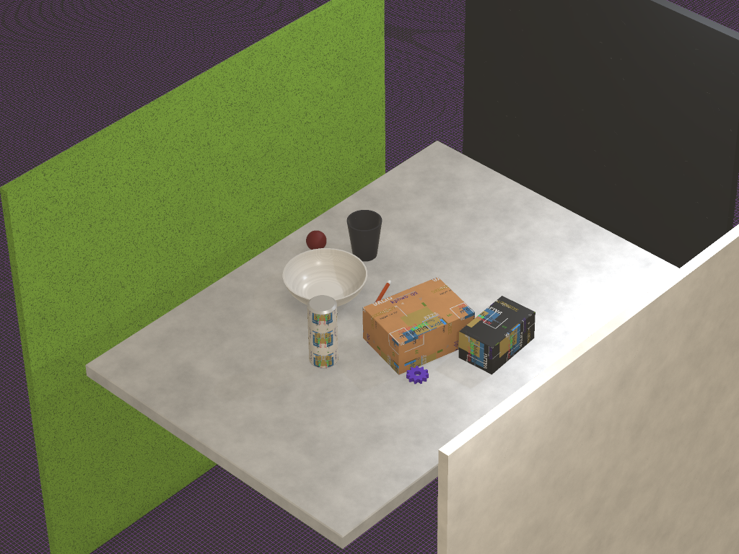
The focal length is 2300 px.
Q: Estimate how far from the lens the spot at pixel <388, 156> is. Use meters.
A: 5.76 m or so.
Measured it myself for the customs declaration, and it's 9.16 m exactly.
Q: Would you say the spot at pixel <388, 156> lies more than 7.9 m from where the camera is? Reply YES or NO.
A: YES
